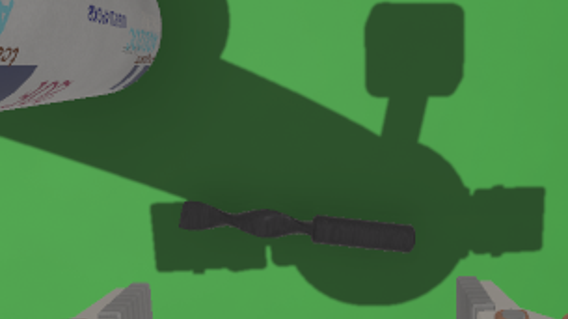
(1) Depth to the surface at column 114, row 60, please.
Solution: 0.164 m
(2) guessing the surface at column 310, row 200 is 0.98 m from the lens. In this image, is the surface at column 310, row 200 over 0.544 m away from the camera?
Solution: No
